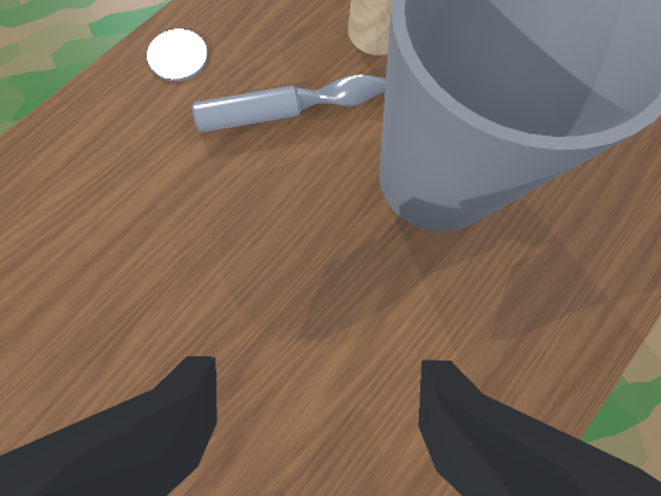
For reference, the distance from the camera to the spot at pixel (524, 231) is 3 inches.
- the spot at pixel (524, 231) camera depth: 3 inches
